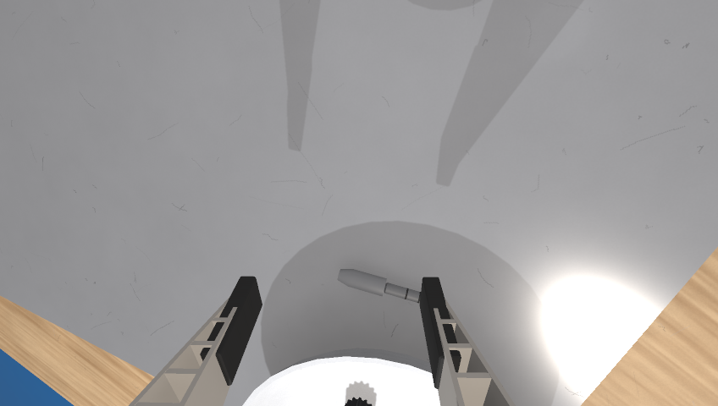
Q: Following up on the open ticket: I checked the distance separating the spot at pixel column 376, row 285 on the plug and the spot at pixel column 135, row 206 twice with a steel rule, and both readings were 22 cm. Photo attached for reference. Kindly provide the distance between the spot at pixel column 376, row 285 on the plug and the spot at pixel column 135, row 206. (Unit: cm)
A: 22 cm
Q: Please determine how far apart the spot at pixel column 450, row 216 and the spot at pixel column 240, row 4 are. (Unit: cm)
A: 20.3 cm
